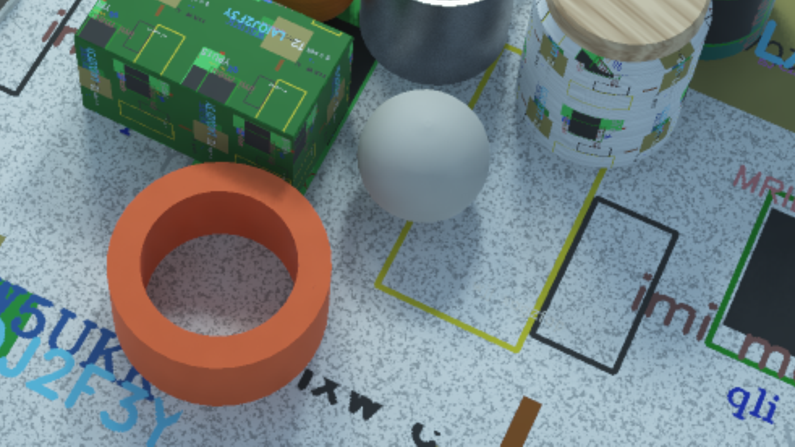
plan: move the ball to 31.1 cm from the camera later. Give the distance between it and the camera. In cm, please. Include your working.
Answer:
Real span ≈ 6.5 cm
Edges: (358, 156), (489, 156)
Span in the image = 489 - 358 = 131 px
Focal length ≈ 2120 px
Depth = focal length * real span / span in the image = 2120 * 6.5 / 131 = 105.2 cm
